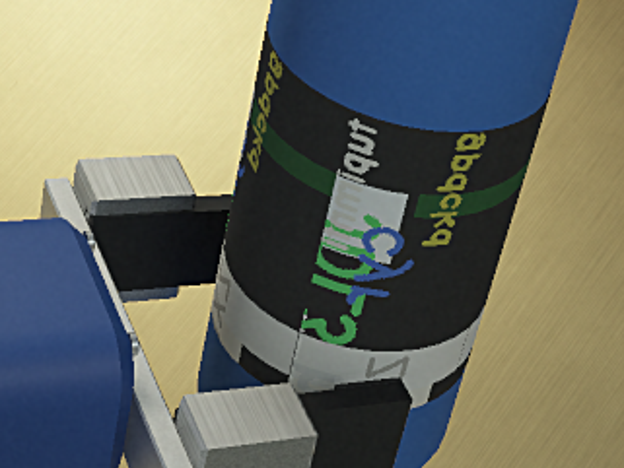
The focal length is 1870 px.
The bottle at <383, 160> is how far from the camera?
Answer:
Approximately 36.6 cm.
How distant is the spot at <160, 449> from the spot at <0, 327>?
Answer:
Approximately 4 cm.
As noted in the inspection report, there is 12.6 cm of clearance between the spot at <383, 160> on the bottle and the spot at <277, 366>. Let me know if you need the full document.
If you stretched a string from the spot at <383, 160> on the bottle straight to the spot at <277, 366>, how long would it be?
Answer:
12.6 cm.
